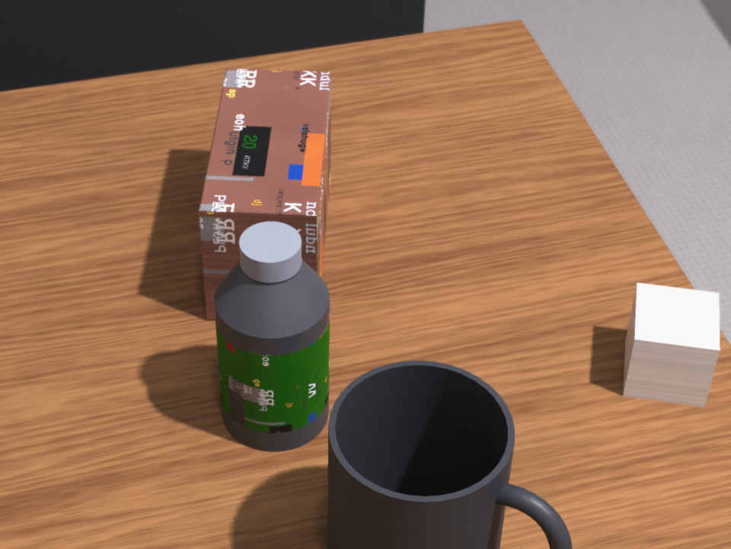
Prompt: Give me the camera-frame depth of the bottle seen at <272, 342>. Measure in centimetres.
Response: approx. 70.9 cm

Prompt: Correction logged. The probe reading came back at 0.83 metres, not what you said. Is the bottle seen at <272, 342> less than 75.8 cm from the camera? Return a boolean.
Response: false

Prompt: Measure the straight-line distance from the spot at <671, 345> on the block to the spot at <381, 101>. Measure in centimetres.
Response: approx. 36.5 cm

